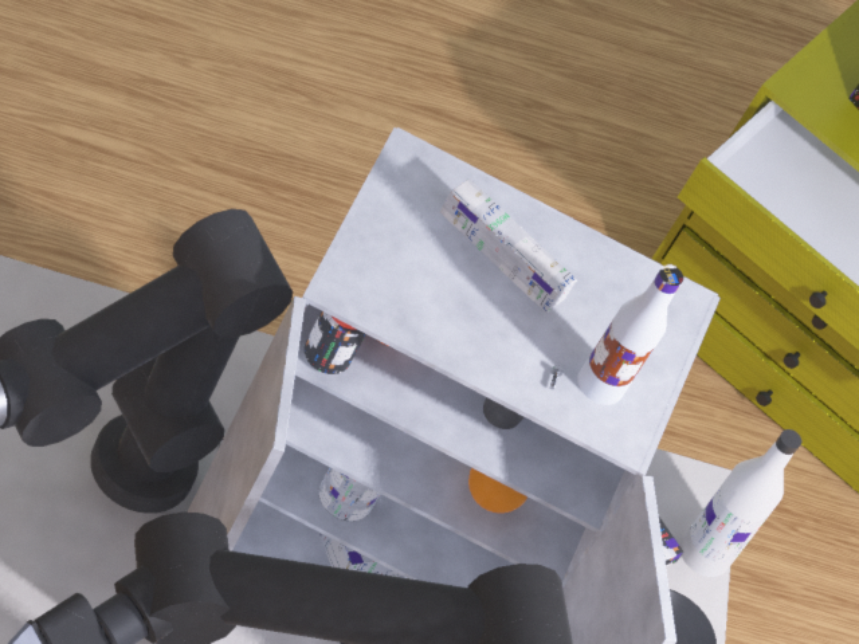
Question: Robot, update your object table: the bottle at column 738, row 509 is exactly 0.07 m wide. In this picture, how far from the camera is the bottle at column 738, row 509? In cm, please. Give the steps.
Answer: Physical size: about 7.0 cm (given)
Endpoints: (721, 484), (765, 517)
Apparent size = sqrt((765 - 721)^2 + (517 - 484)^2) = 55 px
Focal length: about 3240 px
Depth = focal length * physical size / apparent size = 3240 * 7.0 / 55 = 412.4 cm
